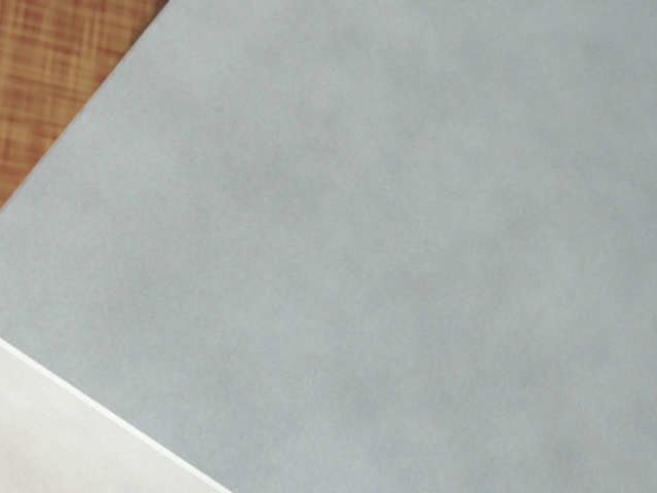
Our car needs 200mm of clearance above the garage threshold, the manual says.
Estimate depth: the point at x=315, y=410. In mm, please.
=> ~229mm.
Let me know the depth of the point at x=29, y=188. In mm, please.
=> ~223mm.
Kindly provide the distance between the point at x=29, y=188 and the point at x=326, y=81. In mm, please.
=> ~72mm.
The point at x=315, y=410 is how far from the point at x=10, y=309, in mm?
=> ~59mm.
